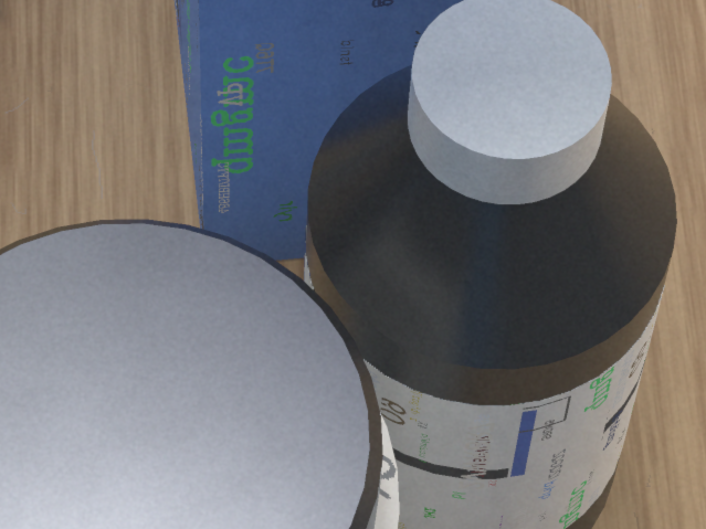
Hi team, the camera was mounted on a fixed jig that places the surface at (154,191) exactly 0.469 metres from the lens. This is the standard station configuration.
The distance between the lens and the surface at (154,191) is 0.469 metres.
